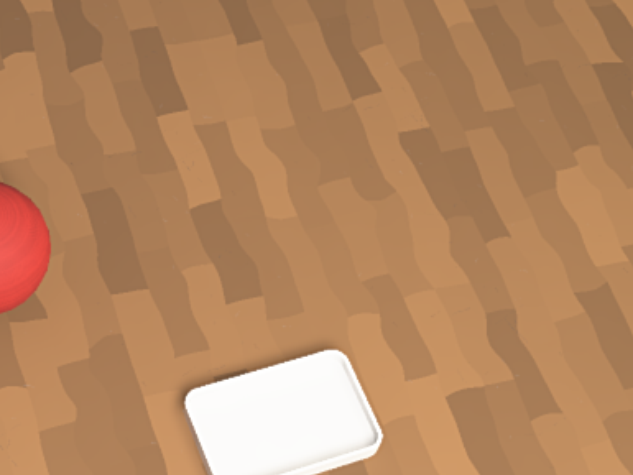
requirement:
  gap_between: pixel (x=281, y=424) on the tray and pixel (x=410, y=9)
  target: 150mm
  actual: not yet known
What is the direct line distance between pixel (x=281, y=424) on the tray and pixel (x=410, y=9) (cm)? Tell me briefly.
Just about 34 centimeters.
